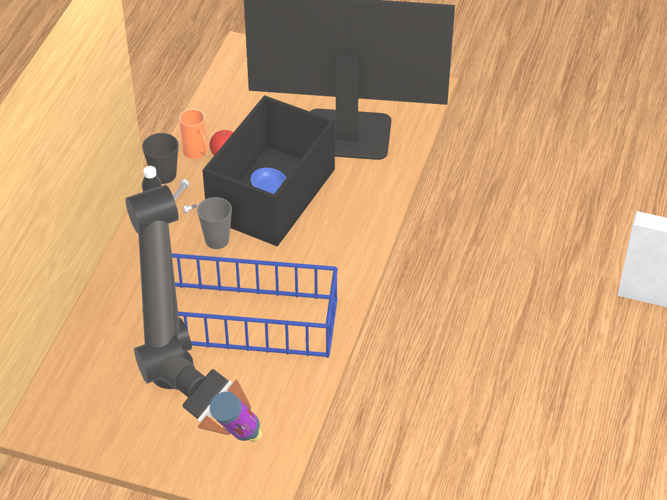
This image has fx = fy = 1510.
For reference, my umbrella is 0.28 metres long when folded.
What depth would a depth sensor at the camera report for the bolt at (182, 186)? The bolt at (182, 186) sits about 3.78 metres away.
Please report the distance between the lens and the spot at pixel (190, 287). Maybe 3.57 metres.
